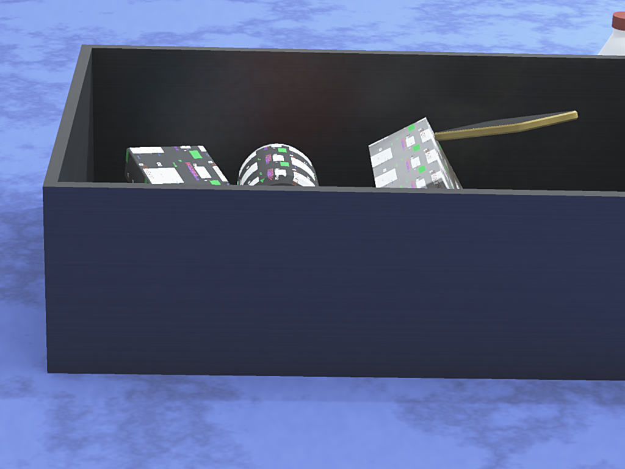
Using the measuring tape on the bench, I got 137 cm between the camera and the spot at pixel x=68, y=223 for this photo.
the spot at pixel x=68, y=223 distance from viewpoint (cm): 137
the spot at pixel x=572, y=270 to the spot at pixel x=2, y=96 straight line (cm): 84
